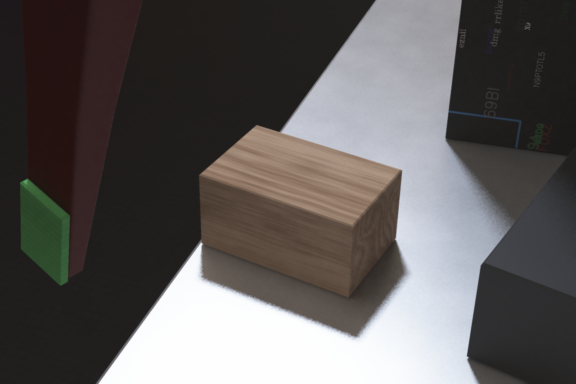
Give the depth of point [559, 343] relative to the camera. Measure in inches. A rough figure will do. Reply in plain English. Depth: 13 inches.
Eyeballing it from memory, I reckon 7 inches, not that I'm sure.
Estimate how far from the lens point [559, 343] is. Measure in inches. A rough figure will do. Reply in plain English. Roughly 13 inches from the viewpoint.
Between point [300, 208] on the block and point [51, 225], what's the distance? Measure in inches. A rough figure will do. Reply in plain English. Estimated: 6 inches.
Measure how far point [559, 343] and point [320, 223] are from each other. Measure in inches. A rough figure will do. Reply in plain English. I'd say 3 inches.
